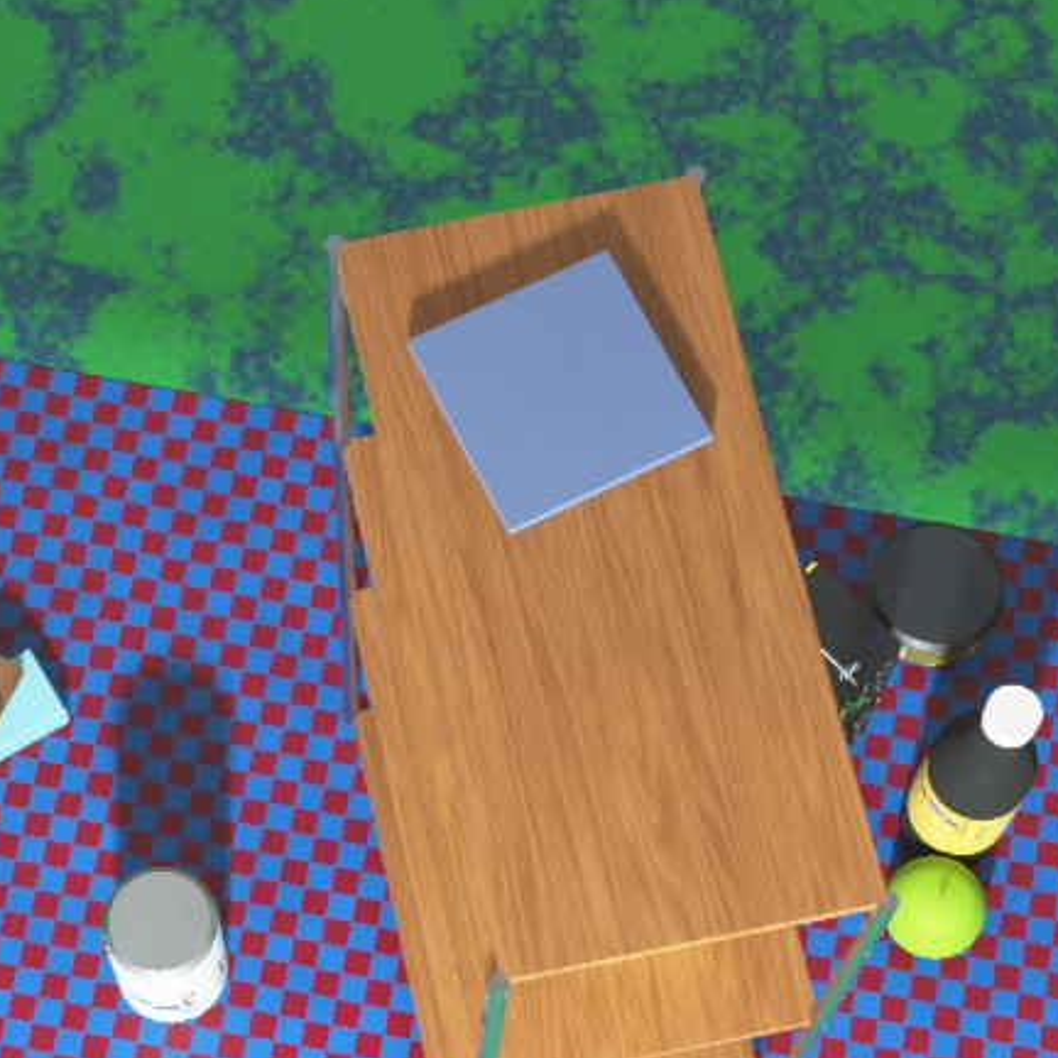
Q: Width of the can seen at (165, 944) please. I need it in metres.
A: 0.06 metres
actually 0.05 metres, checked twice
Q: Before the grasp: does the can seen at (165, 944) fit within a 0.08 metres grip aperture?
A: Yes
